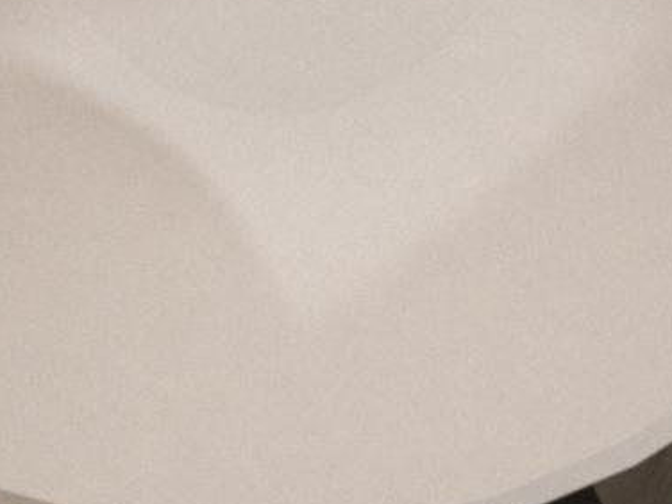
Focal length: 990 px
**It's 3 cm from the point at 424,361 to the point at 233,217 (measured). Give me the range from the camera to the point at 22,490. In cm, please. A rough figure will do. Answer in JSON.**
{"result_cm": 9}

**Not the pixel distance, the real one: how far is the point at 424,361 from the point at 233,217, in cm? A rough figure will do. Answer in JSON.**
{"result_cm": 3}

